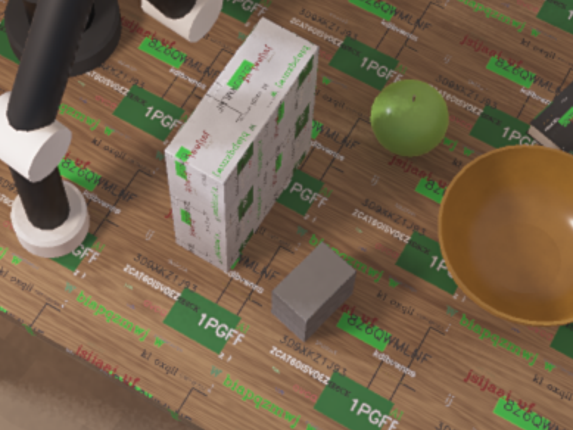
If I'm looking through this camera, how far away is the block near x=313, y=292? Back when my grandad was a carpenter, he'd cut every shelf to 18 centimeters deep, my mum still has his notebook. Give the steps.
Real size ≈ 8.1 cm
Edge pixels: (283, 322), (343, 259)
Apparent size = √((343 - 283)² + (322 - 259)²) = 87 px
Focal length ≈ 1340 px
Depth = focal length · real size / apparent size = 1340 · 8.1 / 87 = 124.8 cm
